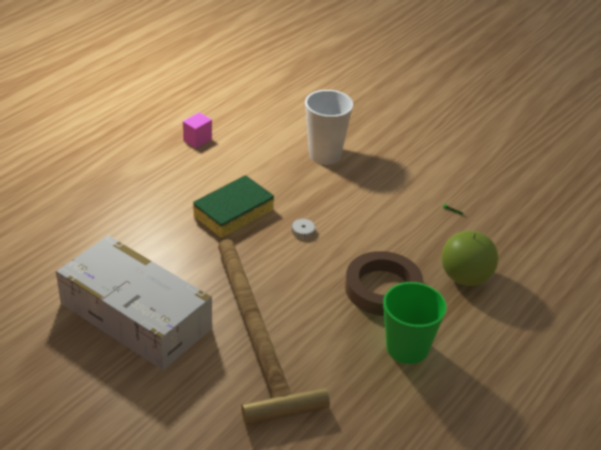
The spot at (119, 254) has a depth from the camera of 4.7 feet.
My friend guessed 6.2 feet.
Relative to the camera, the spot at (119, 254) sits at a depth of 4.7 feet.
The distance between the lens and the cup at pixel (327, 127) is 5.4 feet.
